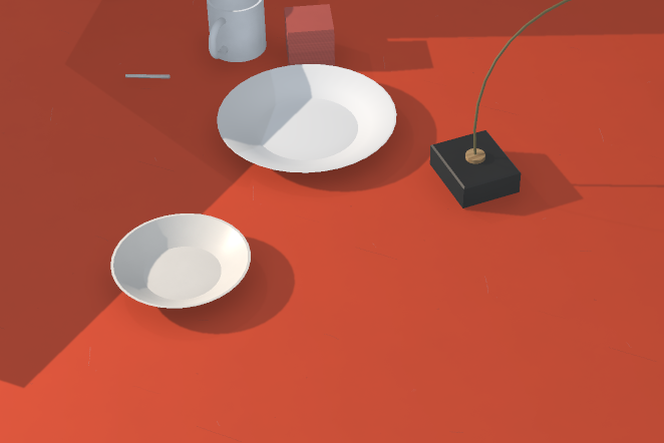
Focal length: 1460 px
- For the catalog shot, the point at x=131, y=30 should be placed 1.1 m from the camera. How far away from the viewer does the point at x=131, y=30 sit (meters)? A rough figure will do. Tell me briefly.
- It's 2 m away.
